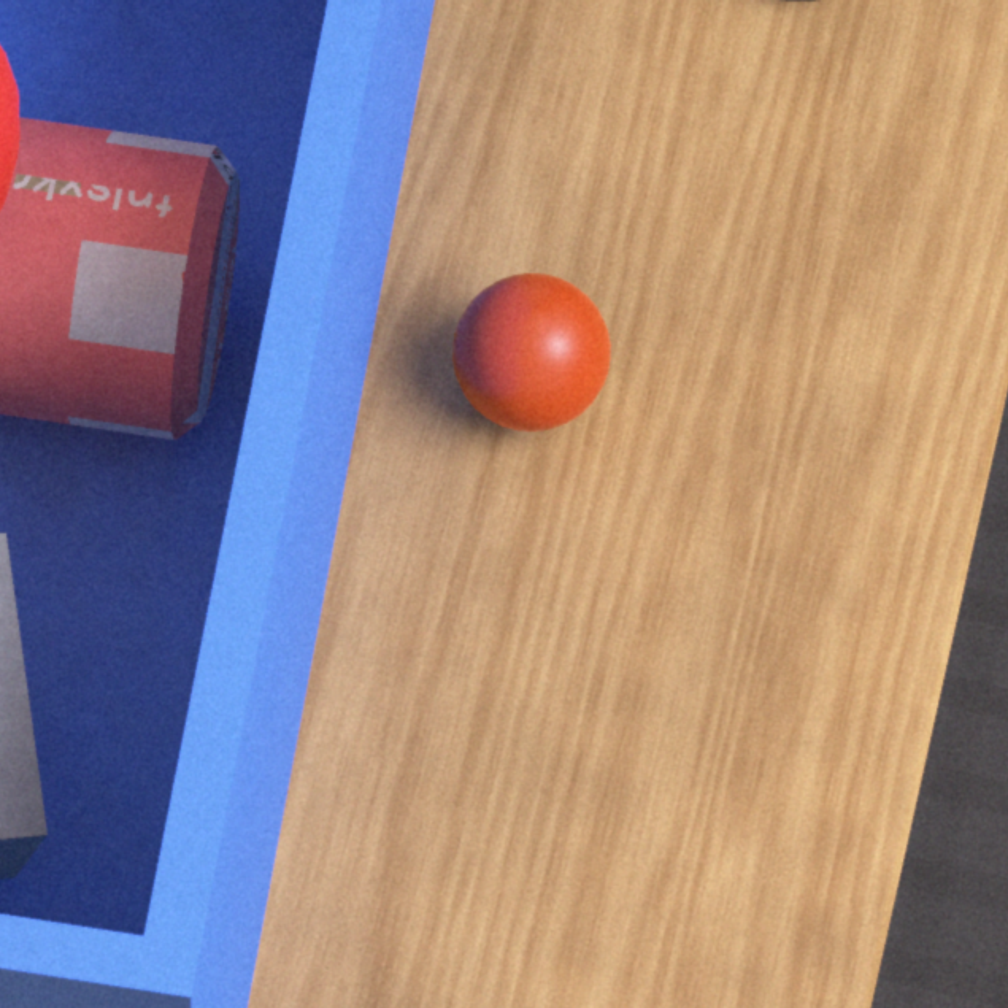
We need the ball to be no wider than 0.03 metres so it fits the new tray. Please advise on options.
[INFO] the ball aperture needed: 0.04 metres
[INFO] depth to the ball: 1.47 metres
